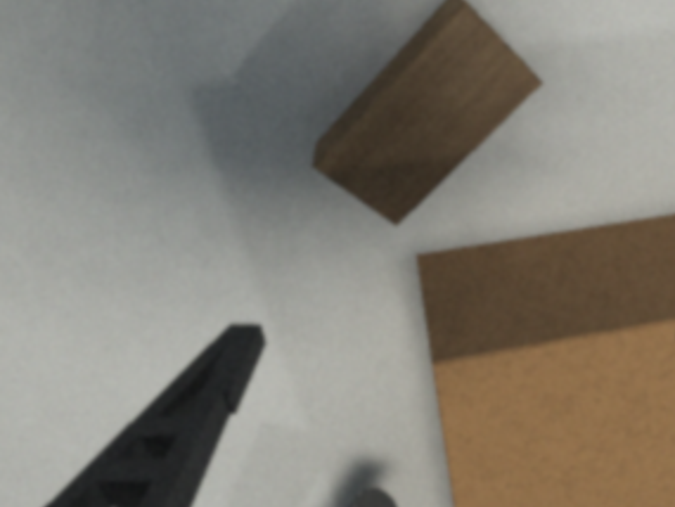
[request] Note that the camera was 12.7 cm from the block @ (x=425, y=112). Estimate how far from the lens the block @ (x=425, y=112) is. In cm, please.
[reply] 12.7 cm from the camera.
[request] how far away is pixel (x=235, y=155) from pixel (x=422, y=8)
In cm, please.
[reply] I get 6.1 cm.
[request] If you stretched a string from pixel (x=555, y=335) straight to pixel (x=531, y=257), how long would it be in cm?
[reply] I get 3.3 cm.
